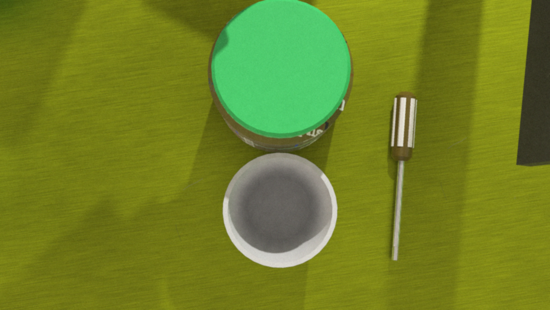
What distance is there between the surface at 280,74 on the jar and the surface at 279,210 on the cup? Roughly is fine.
6 in

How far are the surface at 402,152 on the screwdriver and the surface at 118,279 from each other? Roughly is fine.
9 in

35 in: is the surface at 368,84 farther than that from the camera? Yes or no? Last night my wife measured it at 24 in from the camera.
No

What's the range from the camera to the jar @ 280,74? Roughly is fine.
19 in

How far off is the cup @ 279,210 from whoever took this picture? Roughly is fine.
24 in

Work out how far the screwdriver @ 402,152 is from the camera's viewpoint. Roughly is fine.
23 in

